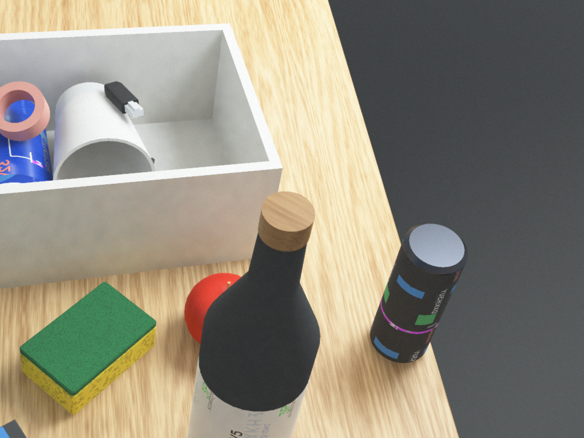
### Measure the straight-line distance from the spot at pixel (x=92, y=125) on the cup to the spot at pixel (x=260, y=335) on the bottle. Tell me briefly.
Estimated: 13.5 in.

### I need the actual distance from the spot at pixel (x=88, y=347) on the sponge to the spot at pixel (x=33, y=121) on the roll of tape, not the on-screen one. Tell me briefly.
They're about 8 in apart.

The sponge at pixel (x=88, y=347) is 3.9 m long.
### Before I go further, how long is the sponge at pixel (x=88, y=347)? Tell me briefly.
That 3.9 m doesn't fit this picture. I'd estimate 3.9 in.

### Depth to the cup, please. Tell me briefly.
Estimated at 32.6 in.

